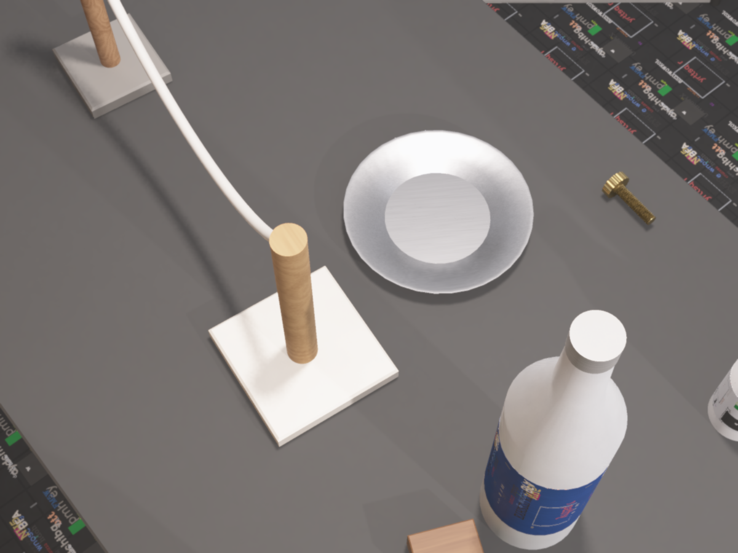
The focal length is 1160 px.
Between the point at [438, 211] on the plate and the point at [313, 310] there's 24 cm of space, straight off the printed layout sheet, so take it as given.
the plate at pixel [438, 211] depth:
125 cm.
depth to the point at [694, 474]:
112 cm.
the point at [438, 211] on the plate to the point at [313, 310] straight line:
24 cm.
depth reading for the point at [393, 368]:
115 cm.
